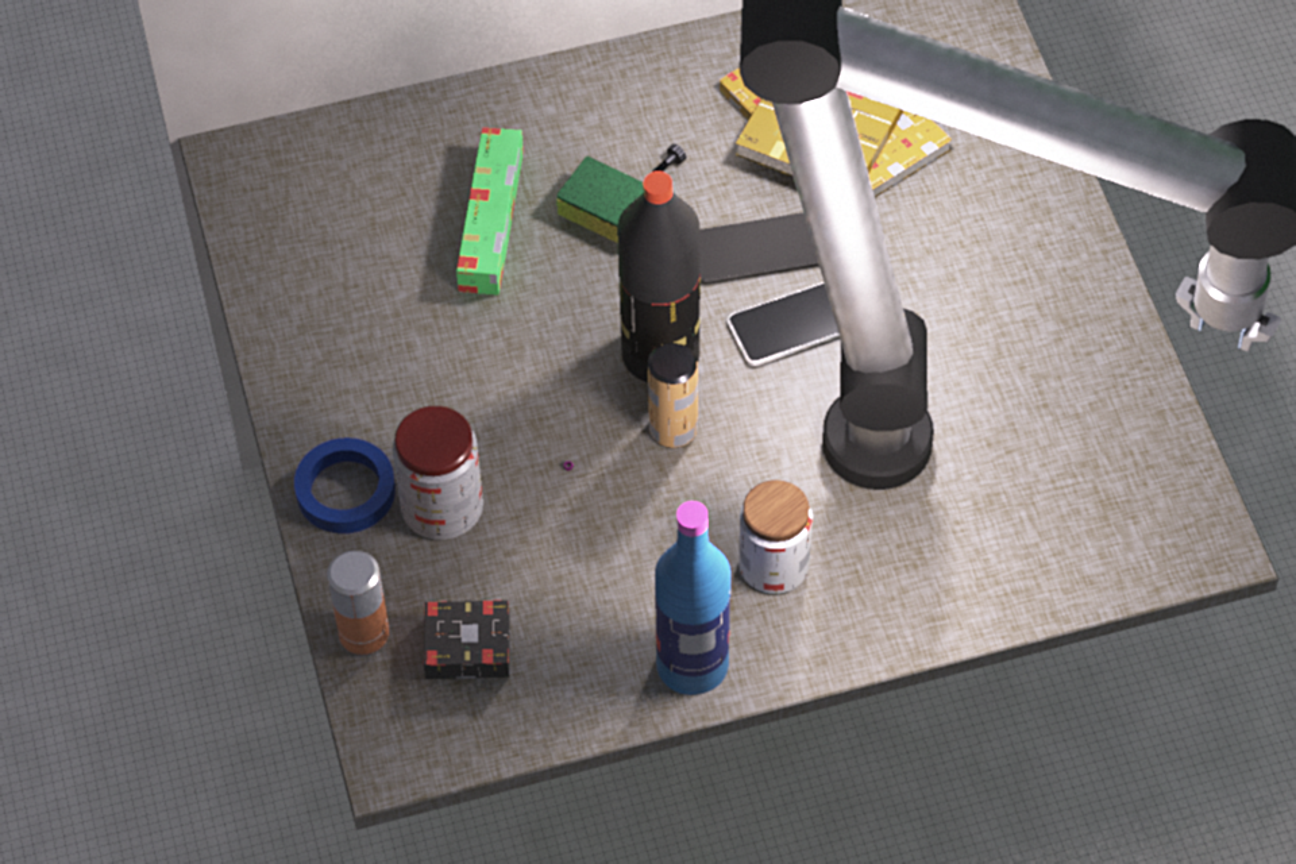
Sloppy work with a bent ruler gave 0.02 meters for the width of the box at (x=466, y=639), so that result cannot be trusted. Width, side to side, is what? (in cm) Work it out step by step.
Distance ≈ 334.5 cm
Endpoints: (424, 639), (509, 639)
Apparent span = 509 - 424 = 85 px
Focal length ≈ 3210 px
Real span = distance * apparent span / focal length = 334.5 * 85 / 3210 = 8.9 cm
